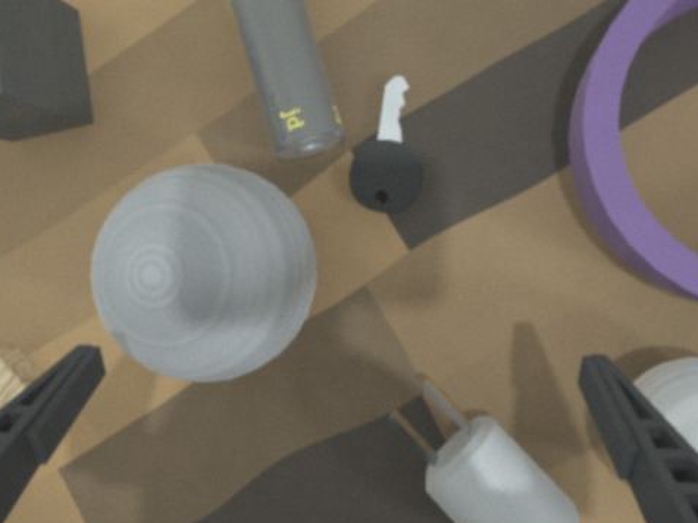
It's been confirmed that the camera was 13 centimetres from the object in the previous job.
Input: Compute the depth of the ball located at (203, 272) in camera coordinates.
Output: Approximately 13 centimetres.
